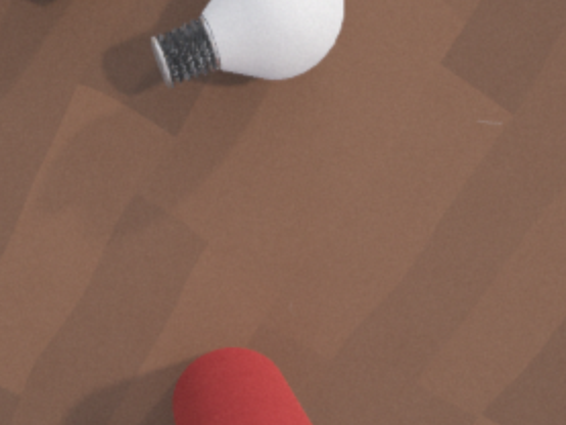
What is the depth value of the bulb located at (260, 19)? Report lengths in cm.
The bulb located at (260, 19) has a depth from the camera of 19cm.
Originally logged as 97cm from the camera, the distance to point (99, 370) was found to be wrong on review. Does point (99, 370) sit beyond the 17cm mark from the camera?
yes
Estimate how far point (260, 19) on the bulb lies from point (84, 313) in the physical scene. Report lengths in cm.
Measured in 3D, the distance from point (260, 19) on the bulb to point (84, 313) is 12cm.
